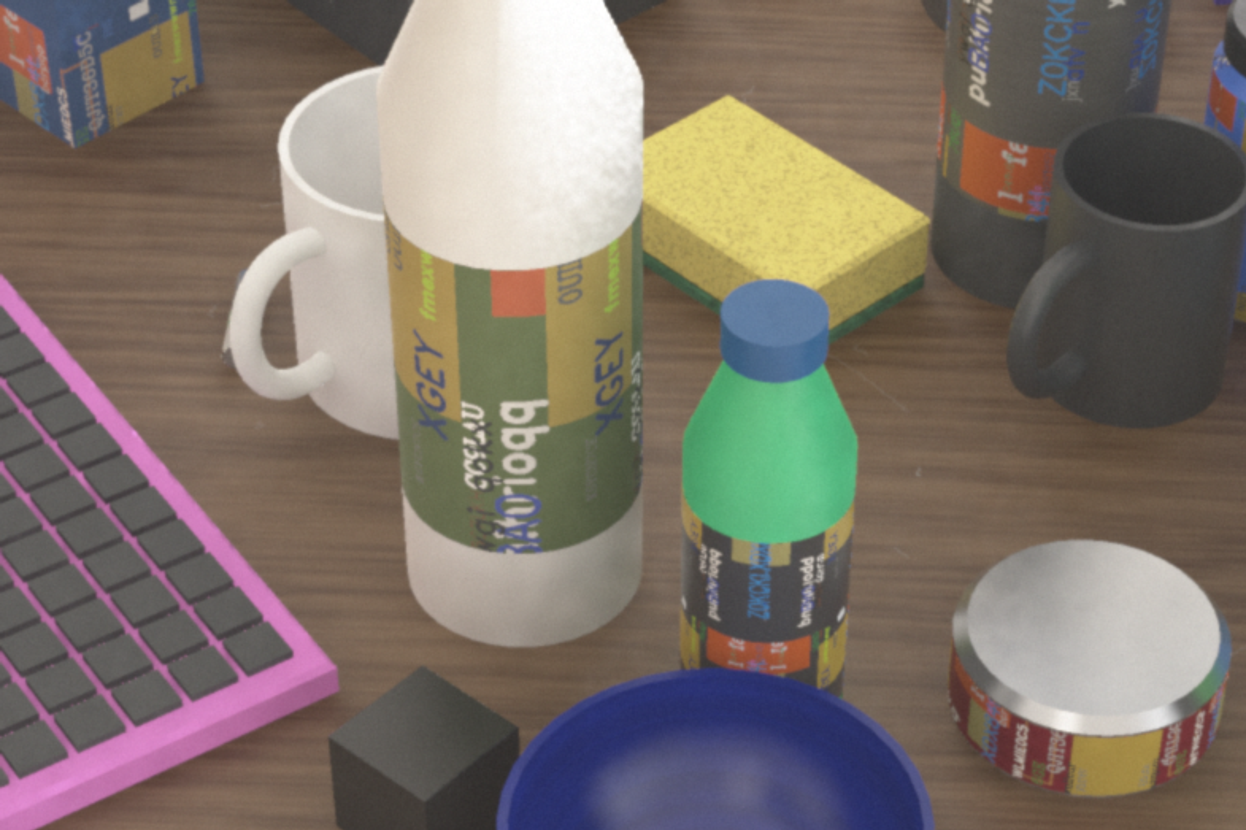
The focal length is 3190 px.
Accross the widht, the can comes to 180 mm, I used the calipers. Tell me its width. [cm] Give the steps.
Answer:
True size ≈ 18.0 cm (your figure)
There's nothing to calculate: the width is 18.0 cm.
